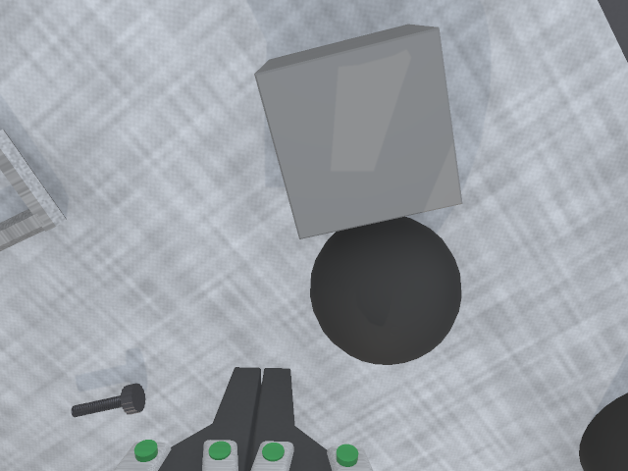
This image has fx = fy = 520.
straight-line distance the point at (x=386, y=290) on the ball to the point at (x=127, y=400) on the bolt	4 inches
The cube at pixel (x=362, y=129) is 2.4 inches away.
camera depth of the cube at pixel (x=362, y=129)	2.4 inches
